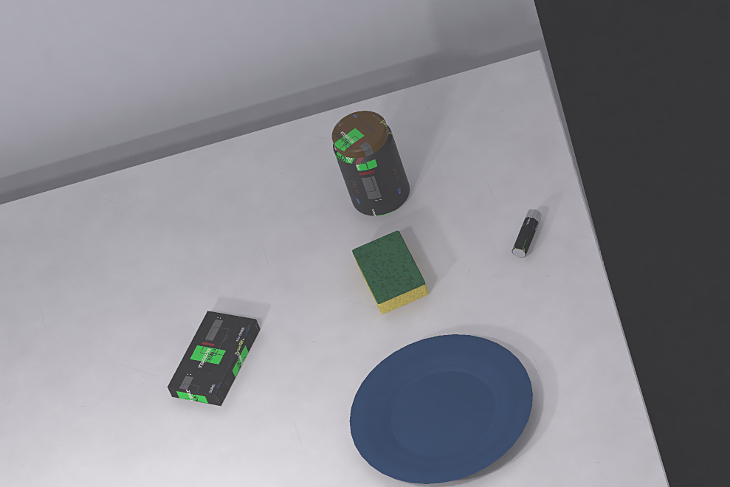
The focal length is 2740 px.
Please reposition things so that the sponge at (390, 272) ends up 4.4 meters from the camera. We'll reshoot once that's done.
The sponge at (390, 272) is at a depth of 3.38 meters.
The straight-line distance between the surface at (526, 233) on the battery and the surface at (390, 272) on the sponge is 0.18 meters.
